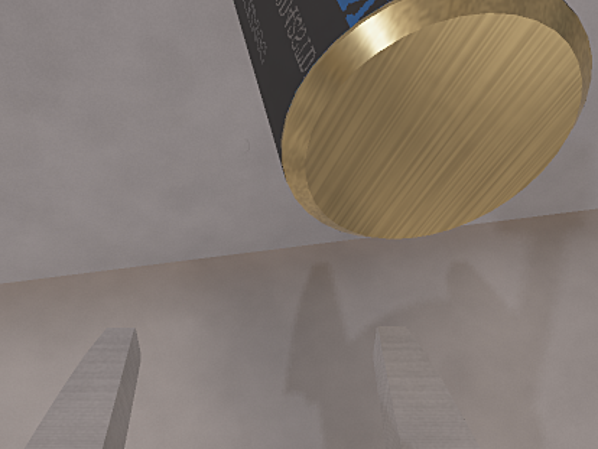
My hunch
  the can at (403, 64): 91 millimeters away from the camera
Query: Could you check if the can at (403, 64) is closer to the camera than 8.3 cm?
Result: no
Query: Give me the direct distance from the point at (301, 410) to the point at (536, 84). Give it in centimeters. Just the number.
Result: 22.1
